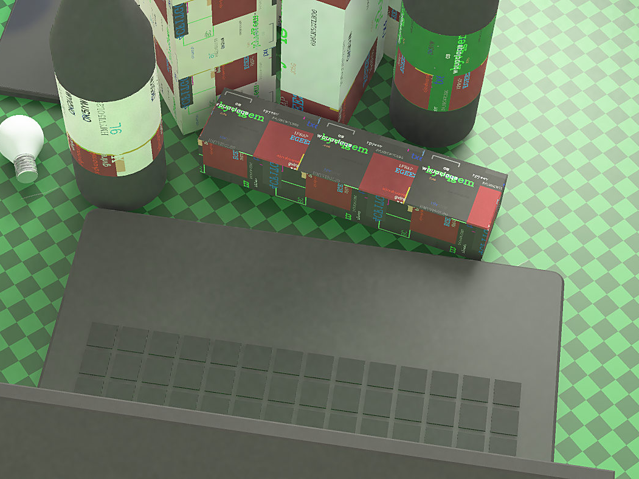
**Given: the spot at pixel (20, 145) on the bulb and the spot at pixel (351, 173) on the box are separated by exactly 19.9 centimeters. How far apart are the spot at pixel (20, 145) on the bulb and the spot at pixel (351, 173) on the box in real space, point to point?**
19.9 centimeters

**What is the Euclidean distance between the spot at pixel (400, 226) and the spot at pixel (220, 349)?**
13.4 centimeters

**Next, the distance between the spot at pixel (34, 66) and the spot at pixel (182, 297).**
19.9 centimeters

